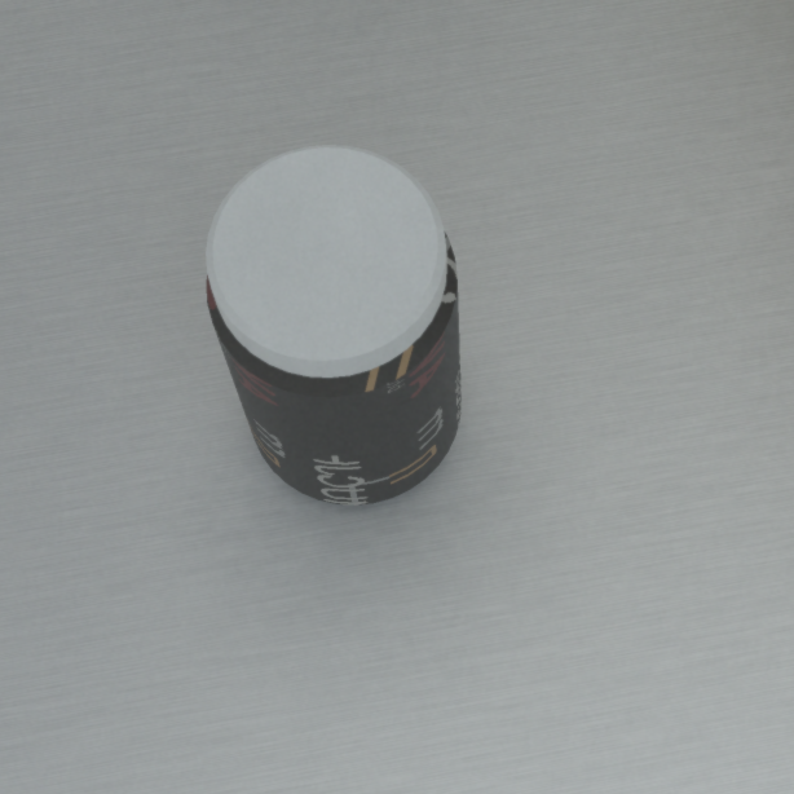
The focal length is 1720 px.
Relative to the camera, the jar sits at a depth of 42.6 centimeters.
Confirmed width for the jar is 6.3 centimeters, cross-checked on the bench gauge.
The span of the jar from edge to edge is 6.3 centimeters.
